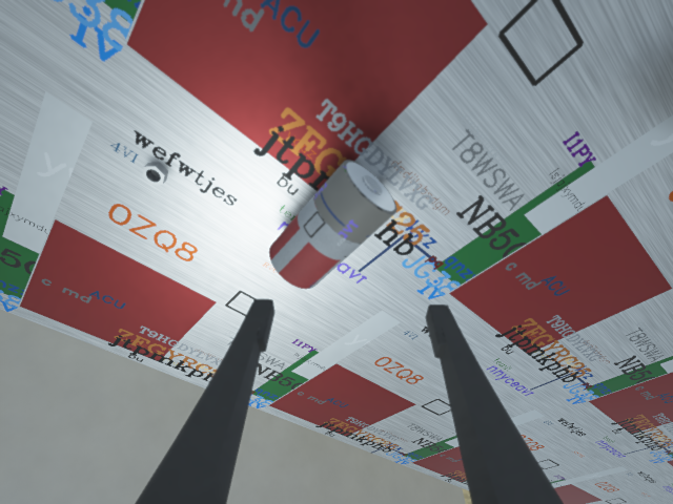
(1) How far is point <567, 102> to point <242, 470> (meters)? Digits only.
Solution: 0.652
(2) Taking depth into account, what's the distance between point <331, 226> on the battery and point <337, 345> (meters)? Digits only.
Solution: 0.137
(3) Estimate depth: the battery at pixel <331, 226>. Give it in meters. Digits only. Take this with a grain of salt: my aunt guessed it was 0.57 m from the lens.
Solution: 0.145
